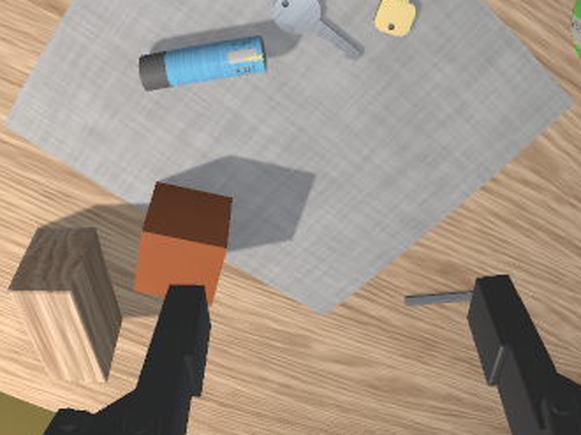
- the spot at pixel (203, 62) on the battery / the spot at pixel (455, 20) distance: 146 mm.
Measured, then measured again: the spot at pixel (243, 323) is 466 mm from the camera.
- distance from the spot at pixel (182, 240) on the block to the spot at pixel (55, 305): 102 mm.
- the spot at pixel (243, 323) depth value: 466 mm.
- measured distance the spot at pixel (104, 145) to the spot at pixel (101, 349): 153 mm.
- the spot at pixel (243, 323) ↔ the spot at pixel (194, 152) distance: 167 mm.
